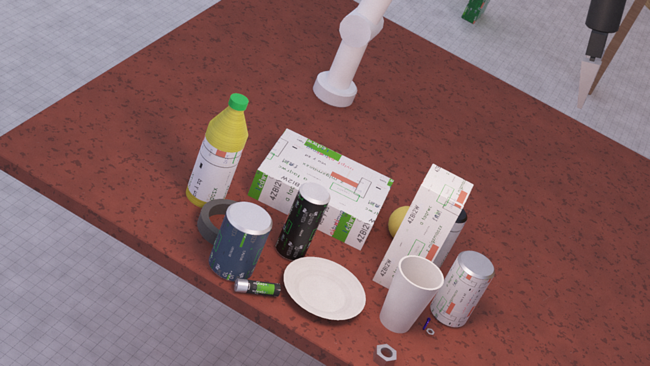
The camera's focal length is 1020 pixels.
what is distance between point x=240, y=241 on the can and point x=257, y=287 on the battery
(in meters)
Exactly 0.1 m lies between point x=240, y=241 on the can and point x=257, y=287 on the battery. 0.1 m.
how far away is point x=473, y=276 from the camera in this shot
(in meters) 1.9 m.
